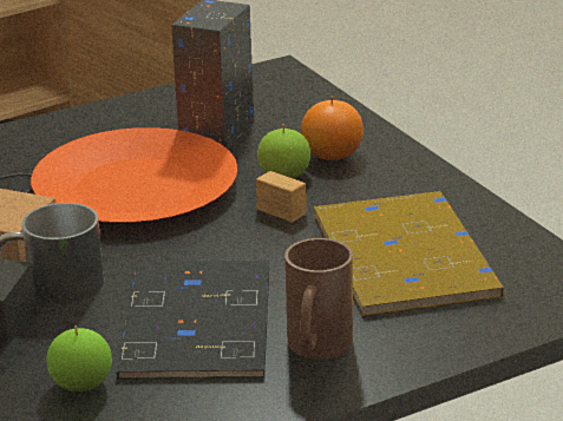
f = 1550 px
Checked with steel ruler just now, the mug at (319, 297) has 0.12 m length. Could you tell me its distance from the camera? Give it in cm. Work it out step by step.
Actual size ≈ 12.0 cm (as stated)
Edge pixels: (318, 238), (318, 357)
Size in pixels = 357 - 238 = 119 px
Distance from the camera = focal length * actual size / size in pixels = 1550 * 12.0 / 119 = 156.3 cm
